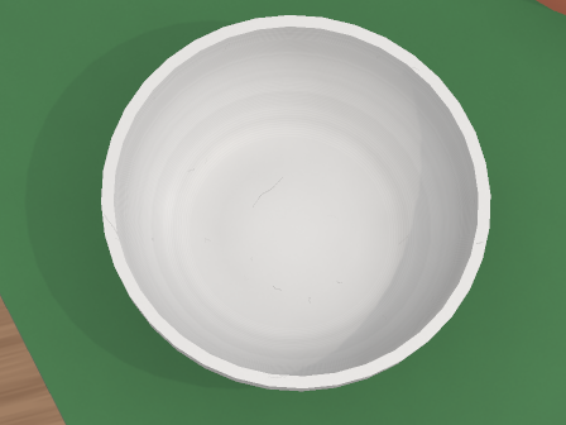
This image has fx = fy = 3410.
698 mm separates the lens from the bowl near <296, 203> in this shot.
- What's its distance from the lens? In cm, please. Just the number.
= 69.8
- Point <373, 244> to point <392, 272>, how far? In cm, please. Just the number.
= 0.7
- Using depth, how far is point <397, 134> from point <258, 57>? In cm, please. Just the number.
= 3.3
